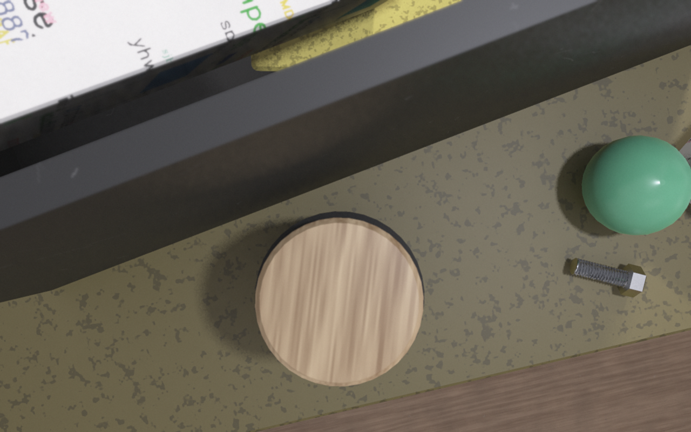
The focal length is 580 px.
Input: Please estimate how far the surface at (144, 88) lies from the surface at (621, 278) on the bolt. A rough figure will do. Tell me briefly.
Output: They're about 27 cm apart.
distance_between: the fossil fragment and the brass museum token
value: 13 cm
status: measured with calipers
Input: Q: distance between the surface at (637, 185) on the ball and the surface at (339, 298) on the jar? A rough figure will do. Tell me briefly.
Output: approx 16 cm
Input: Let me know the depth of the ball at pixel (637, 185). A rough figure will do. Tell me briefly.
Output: 29 cm.
